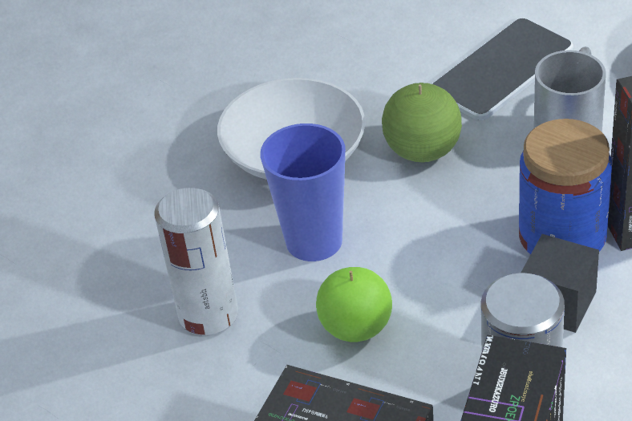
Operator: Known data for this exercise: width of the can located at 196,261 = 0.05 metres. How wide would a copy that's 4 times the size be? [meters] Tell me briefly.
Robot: That comes to 0.2 metres.
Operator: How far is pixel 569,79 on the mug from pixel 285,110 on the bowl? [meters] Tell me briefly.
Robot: Straight line: 0.27 metres.
